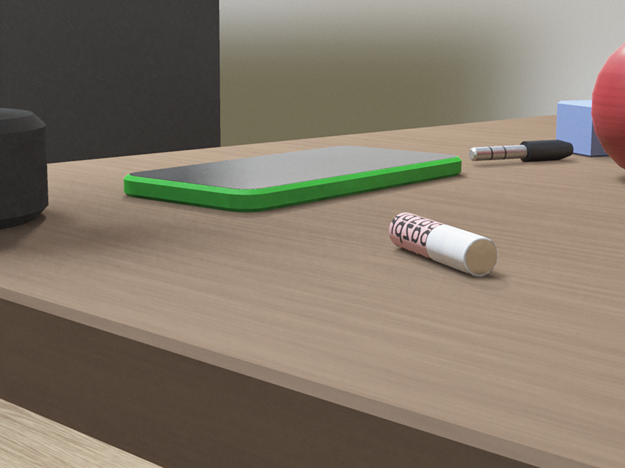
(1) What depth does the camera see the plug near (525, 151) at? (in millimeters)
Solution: Somewhere near 560 mm.
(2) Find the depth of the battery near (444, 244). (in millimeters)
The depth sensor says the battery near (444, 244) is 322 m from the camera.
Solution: I think there's been a mix-up: it looks like 322 mm, not 322 m.
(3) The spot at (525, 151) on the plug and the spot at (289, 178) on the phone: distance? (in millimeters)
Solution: About 160 mm, straight-line.
